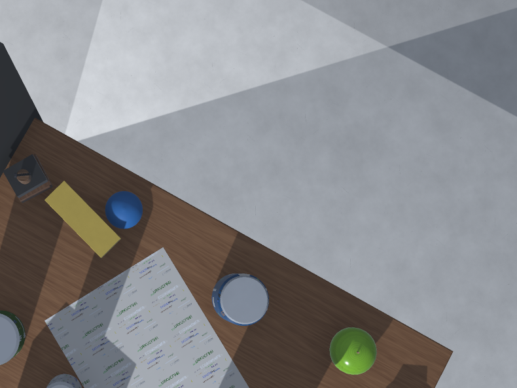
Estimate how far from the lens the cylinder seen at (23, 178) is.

1.68 m

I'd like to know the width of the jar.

0.08 m

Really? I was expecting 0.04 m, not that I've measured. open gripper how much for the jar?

0.08 m

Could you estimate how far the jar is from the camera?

1.65 m

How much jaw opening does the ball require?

0.05 m

